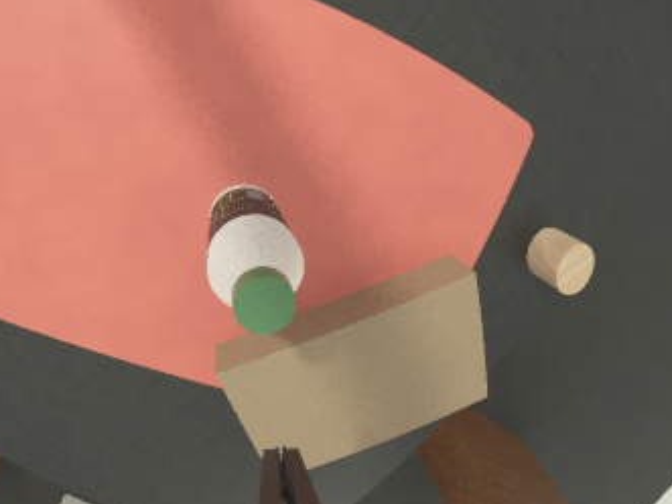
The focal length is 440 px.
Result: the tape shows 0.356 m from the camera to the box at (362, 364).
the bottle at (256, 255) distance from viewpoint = 0.215 m.
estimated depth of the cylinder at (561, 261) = 0.374 m.
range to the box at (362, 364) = 0.356 m.
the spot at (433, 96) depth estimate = 0.344 m.
